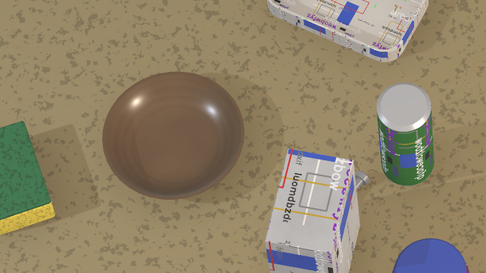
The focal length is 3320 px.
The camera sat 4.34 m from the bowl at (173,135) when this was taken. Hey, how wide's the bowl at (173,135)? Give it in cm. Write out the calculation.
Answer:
Distance from the camera ≈ 434.0 cm, as given
Edges: (103, 135), (244, 135)
Size in the image = 244 − 103 = 141 px
True size = distance from the camera × size in the image / focal length = 434.0 × 141 / 3320 = 18.4 cm
